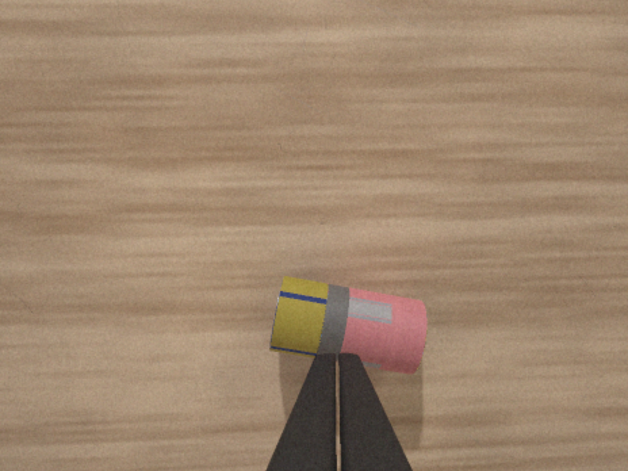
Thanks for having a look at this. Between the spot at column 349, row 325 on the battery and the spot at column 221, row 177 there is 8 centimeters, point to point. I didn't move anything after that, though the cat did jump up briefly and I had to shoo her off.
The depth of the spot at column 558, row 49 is 17.4 centimeters.
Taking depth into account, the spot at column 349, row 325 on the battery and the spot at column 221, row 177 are 8 centimeters apart.
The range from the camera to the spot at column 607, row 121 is 17.6 centimeters.
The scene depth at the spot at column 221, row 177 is 18 centimeters.
